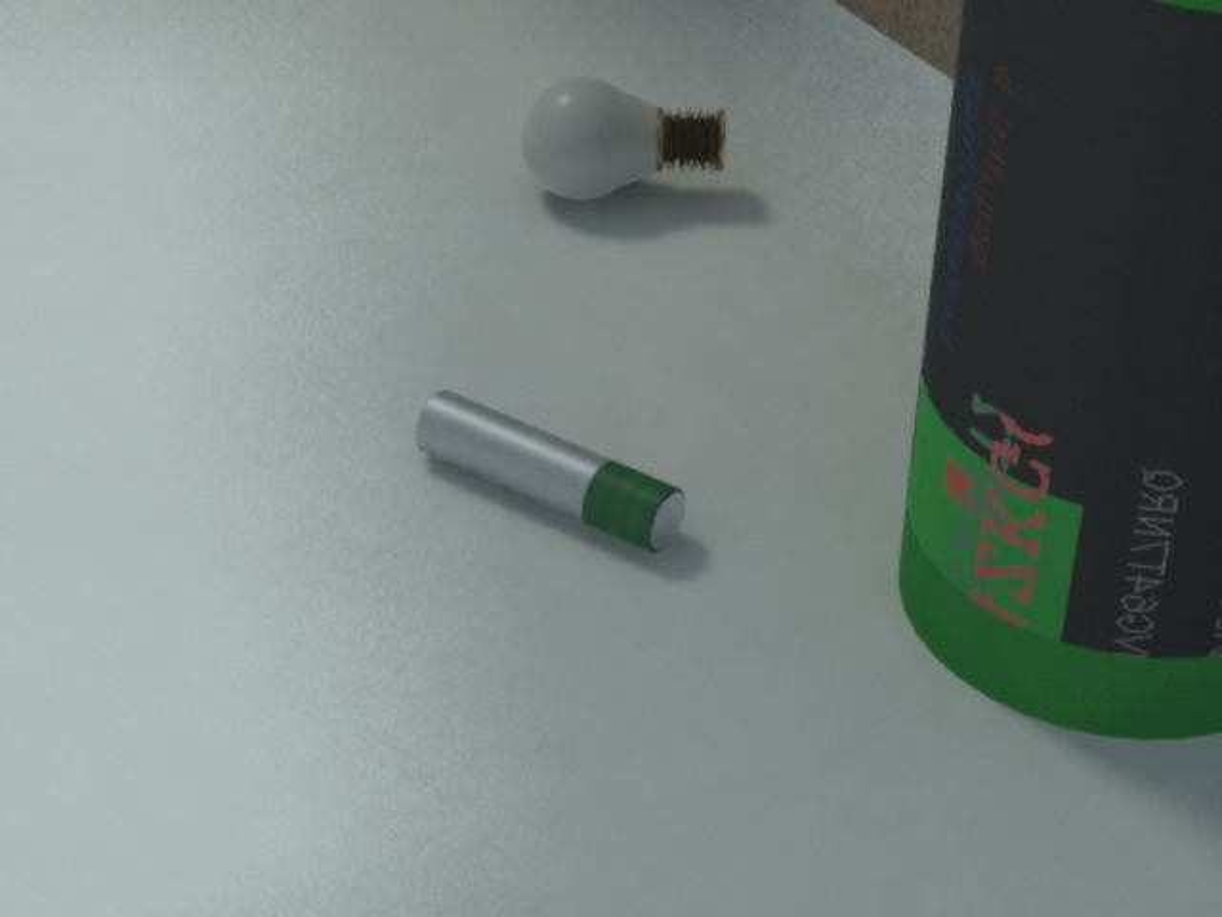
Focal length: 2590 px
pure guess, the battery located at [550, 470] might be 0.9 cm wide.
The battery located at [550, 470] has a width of 1 cm.
